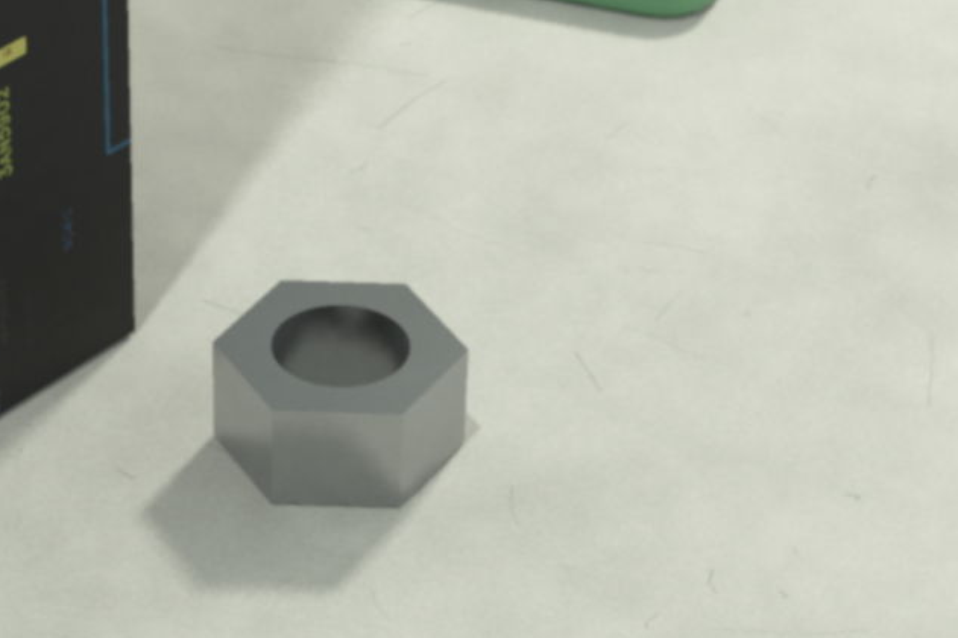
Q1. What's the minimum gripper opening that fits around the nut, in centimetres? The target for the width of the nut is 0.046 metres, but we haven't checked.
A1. 3.7 cm

